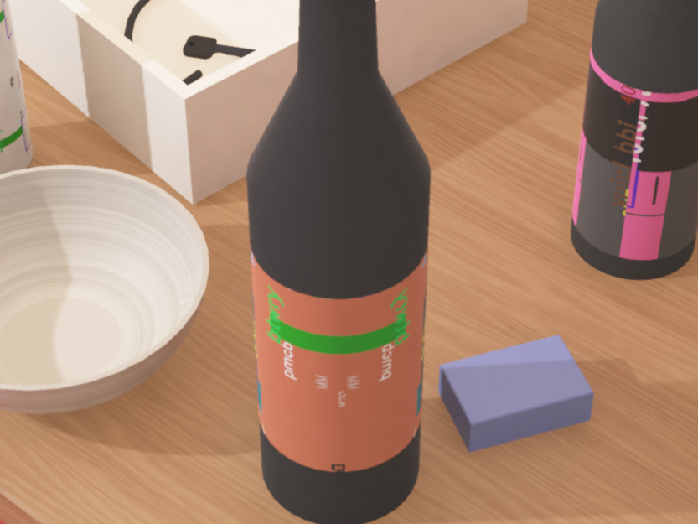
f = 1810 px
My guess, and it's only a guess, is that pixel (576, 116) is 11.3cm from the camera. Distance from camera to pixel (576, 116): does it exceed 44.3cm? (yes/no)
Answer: yes
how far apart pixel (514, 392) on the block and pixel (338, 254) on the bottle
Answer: Going straight from pixel (514, 392) on the block to pixel (338, 254) on the bottle covers 18.7cm.
